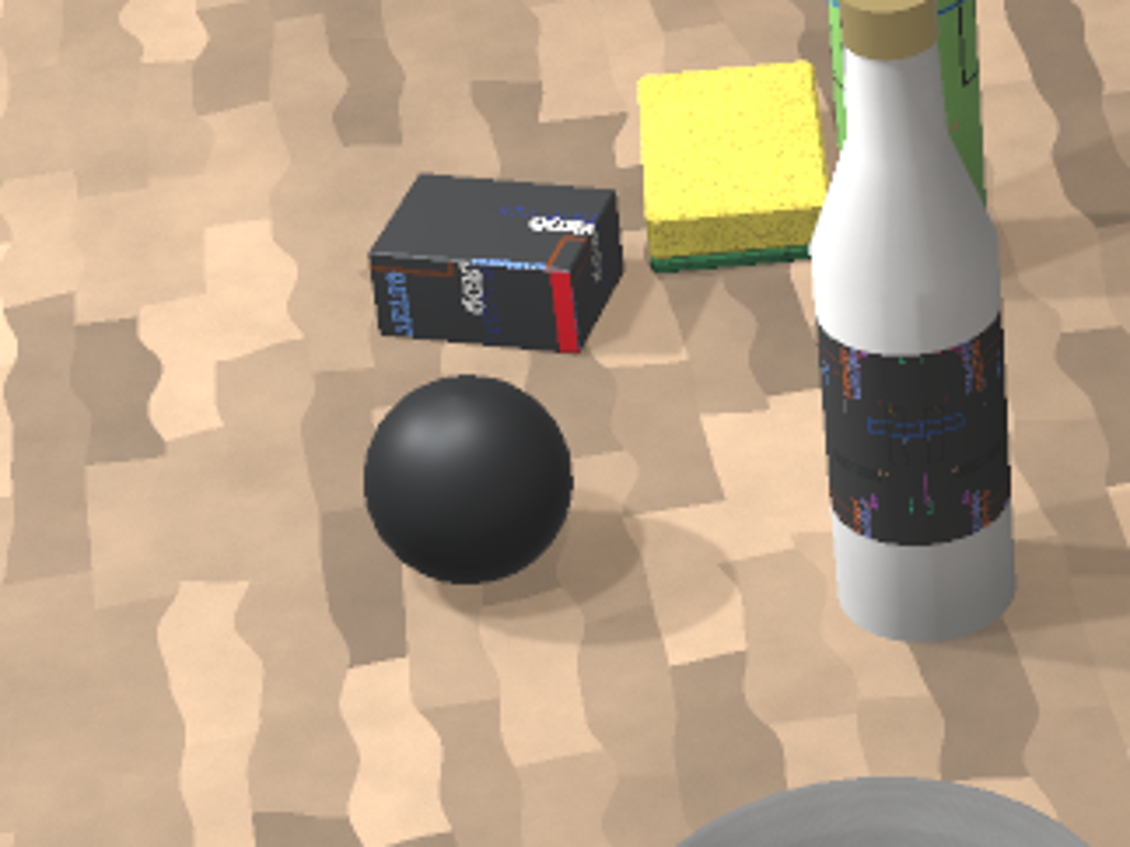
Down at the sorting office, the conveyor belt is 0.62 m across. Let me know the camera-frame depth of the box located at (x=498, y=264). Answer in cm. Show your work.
True span: about 6.3 cm
Edge pixels: (489, 343), (503, 182)
Apparent span = sqrt((503 - 489)^2 + (343 - 182)^2) = 162 px
Focal length: about 4270 px
Depth = focal length * true span / apparent span = 4270 * 6.3 / 162 = 166.1 cm
